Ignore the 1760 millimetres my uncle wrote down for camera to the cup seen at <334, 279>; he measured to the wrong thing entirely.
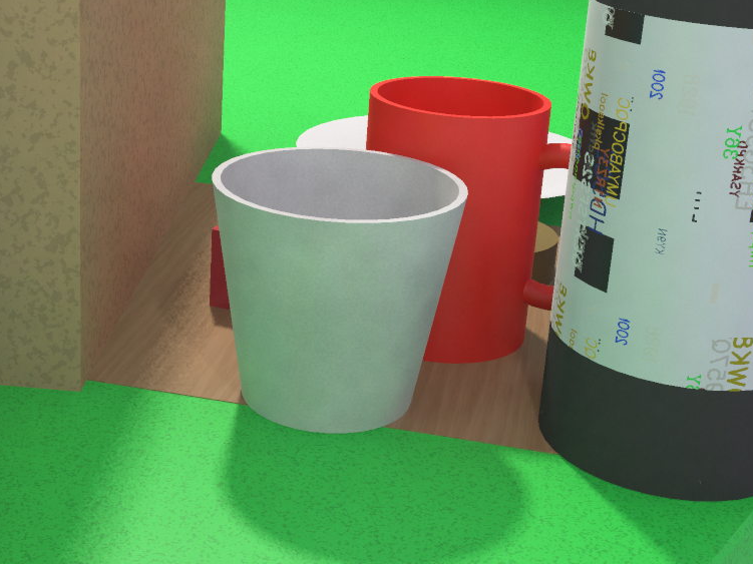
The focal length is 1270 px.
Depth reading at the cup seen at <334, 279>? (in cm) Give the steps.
Actual span ~ 7.5 cm
Edge pixels: (228, 290), (441, 290)
Apparent span = 441 - 228 = 213 px
Distance from the camera = focal length * actual span / apparent span = 1270 * 7.5 / 213 = 44.7 cm
